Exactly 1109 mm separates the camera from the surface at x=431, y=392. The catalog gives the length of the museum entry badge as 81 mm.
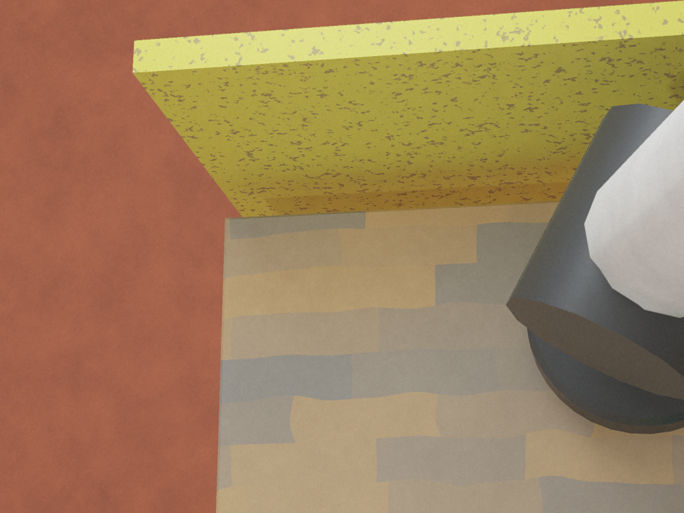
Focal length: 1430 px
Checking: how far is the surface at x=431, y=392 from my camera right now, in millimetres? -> 1109 mm
